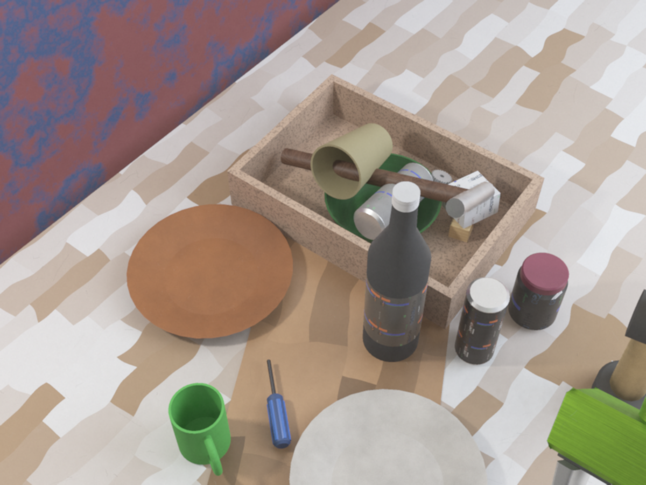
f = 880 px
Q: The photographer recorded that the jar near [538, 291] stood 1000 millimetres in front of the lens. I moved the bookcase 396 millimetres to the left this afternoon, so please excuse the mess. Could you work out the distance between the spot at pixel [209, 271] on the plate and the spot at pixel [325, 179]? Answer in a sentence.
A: The spot at pixel [209, 271] on the plate and the spot at pixel [325, 179] are 188 millimetres apart.
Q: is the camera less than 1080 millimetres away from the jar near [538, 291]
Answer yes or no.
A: Yes
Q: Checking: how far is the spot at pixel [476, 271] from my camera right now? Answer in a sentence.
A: Measured from the camera, the spot at pixel [476, 271] is 1055 millimetres away.
